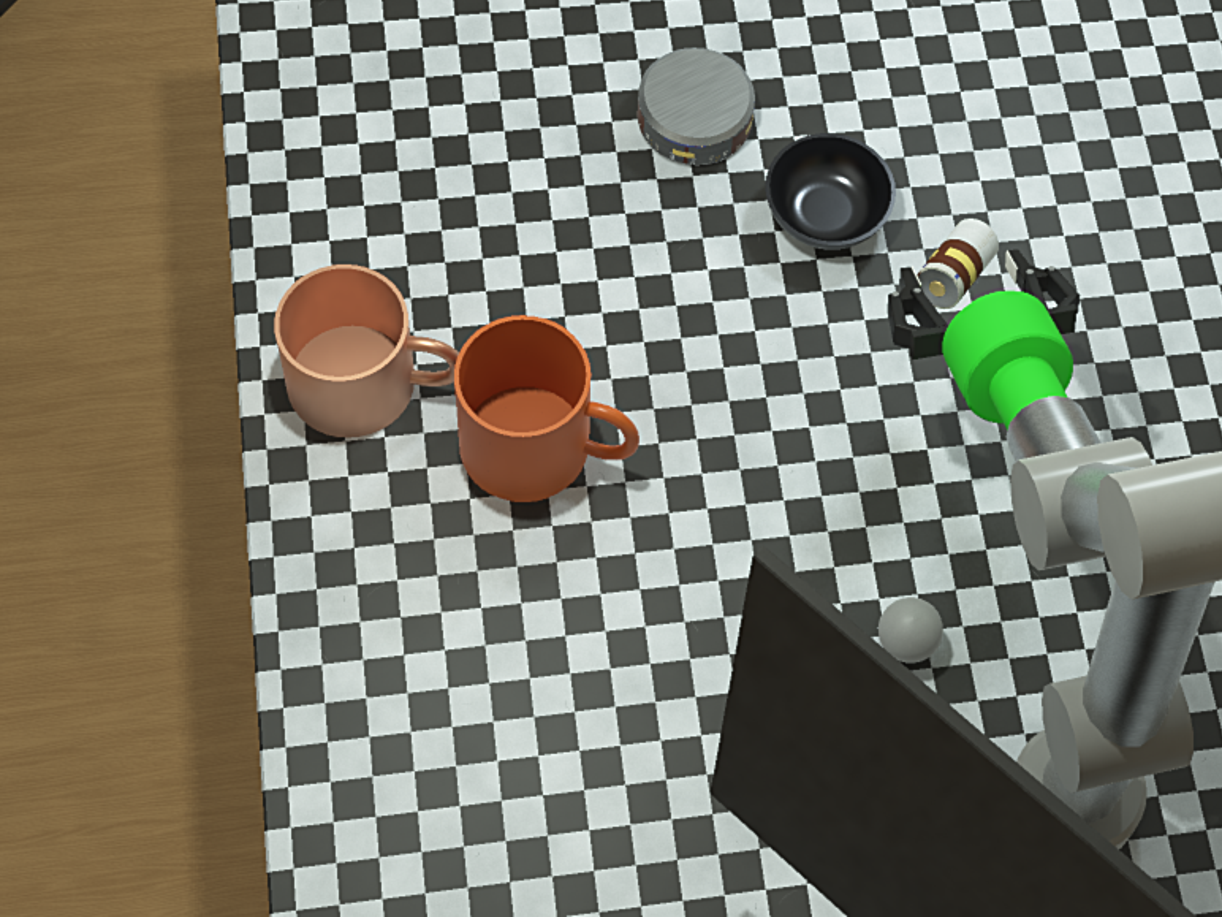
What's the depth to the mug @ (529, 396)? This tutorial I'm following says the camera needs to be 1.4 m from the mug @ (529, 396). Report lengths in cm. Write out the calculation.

Physical size ≈ 9.6 cm
Endpoints: (460, 440), (589, 374)
Size in pixels = √((589 − 460)² + (440 − 374)²) = 145 px
Focal length ≈ 2480 px
Distance = focal length × physical size ÷ size in pixels = 2480 × 9.6 ÷ 145 = 164.2 cm
